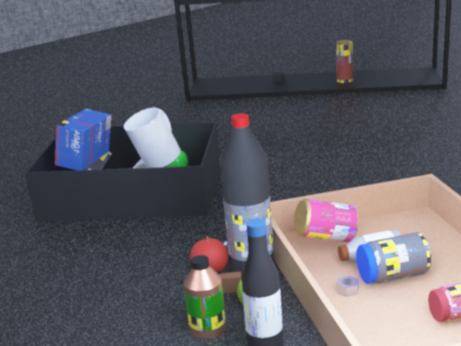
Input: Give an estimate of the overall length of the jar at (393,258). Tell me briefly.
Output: Along its longest axis, the jar at (393,258) measures 13.3 cm.
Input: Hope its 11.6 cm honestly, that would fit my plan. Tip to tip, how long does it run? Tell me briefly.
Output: The overall length of the jar at (393,258) works out to 13.3 cm.
